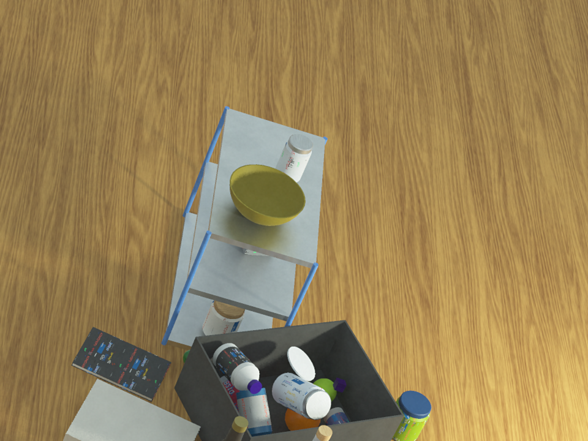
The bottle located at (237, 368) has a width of 6 cm.
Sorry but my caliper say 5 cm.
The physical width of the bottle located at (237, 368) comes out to 5 cm.
